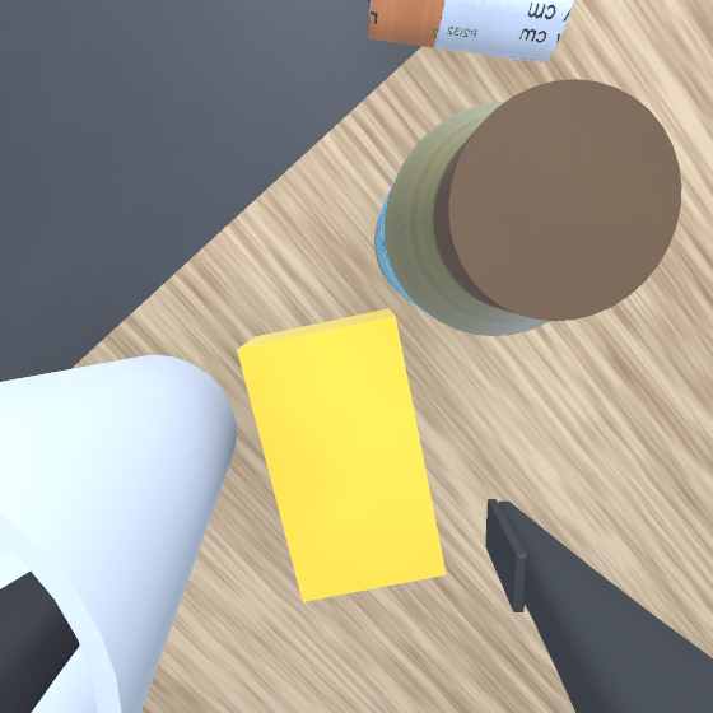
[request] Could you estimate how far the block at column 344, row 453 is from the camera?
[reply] approx. 14.2 cm
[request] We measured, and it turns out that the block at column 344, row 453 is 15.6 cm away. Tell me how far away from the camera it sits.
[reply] 15.6 cm
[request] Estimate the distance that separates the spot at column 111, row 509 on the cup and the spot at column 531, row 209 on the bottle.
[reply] approx. 8.1 cm
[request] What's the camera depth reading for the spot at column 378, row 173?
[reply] approx. 16.6 cm
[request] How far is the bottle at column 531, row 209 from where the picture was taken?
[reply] approx. 6.9 cm
